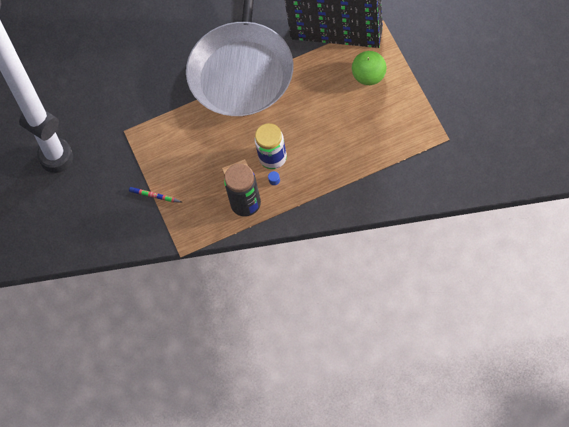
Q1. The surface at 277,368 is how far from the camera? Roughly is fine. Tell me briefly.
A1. In camera coordinates, the surface at 277,368 has a depth of 418 cm.

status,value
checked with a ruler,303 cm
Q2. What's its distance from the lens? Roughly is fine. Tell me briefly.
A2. The camera sees the surface at 277,368 at a depth of 303 cm.

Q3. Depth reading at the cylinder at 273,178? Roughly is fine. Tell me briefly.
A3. Measured from the camera, the cylinder at 273,178 is 246 cm away.

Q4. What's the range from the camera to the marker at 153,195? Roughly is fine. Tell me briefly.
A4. The depth of the marker at 153,195 is 248 cm.

